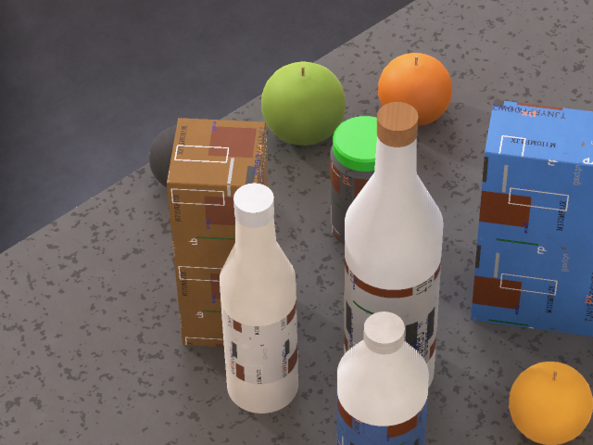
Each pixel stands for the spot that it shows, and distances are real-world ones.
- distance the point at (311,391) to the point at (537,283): 0.21 m
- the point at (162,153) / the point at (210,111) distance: 1.35 m
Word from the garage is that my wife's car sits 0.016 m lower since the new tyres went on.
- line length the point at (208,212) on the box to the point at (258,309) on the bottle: 0.09 m
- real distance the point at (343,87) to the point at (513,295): 0.33 m
